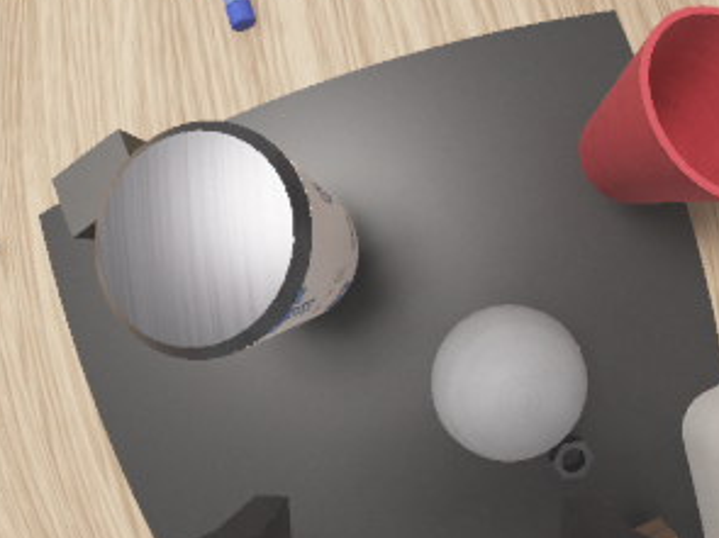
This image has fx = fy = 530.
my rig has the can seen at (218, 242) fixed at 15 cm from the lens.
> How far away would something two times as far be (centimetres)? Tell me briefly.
That comes to 30 cm.
